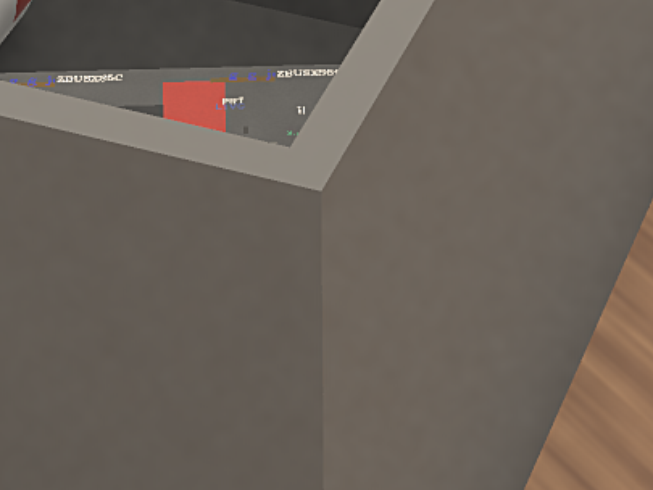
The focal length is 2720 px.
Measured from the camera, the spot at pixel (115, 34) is 68.2cm away.
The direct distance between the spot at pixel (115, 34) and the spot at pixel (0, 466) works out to 26.2cm.
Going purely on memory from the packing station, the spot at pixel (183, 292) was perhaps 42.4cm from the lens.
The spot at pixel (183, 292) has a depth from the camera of 39.5cm.
